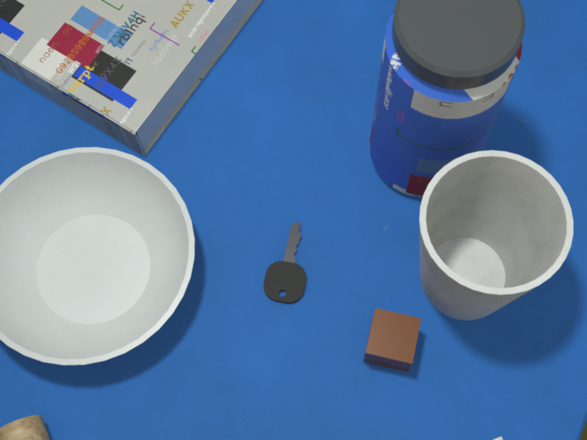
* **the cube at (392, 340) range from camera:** 480 mm.
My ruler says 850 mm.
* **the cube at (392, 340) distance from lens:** 850 mm.
